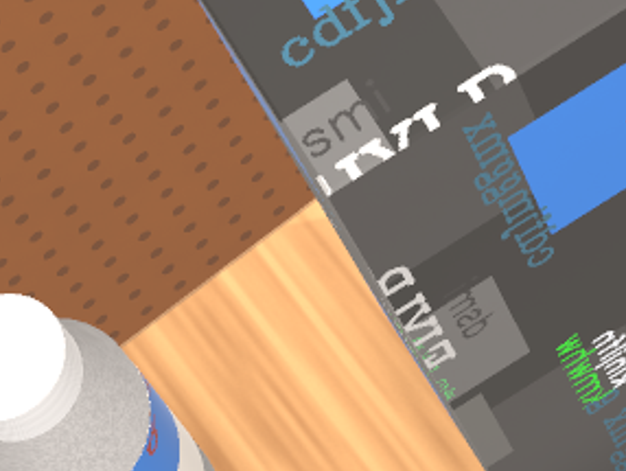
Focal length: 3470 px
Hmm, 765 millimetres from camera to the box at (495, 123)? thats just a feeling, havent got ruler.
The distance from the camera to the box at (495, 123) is 656 millimetres.
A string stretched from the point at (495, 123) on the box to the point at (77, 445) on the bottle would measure 160 millimetres.
